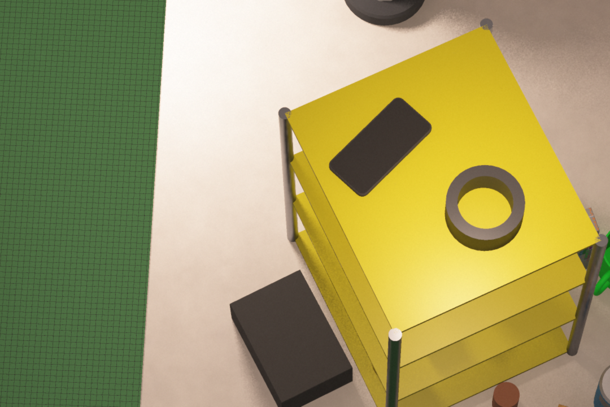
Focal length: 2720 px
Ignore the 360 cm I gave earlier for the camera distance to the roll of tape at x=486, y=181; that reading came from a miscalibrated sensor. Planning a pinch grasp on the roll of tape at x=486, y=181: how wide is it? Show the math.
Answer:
Distance ≈ 370.0 cm
Edge pixels: (446, 203), (523, 212)
Apparent size = √((523 - 446)² + (212 - 203)²) = 78 px
Physical size = distance · apparent size / focal length = 370.0 · 78 / 2720 = 10.6 cm
